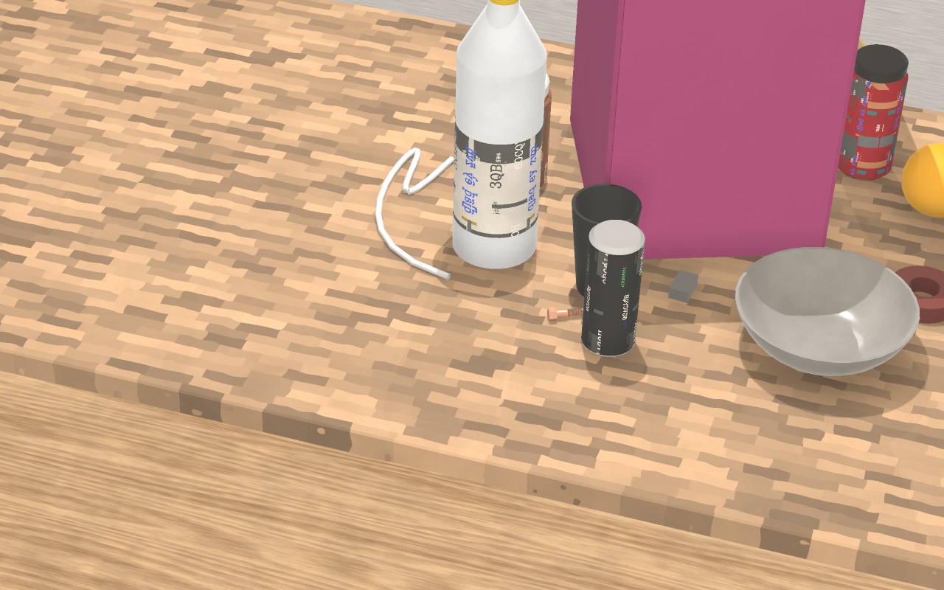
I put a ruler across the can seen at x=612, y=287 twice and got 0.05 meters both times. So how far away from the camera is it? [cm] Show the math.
Real size ≈ 5.0 cm (given)
Edges: (585, 286), (639, 290)
Size in pixels = √((639 - 585)² + (290 - 286)²) = 54 px
Focal length ≈ 2060 px
Depth = focal length × real size / size in pixels = 2060 × 5.0 / 54 = 190.7 cm
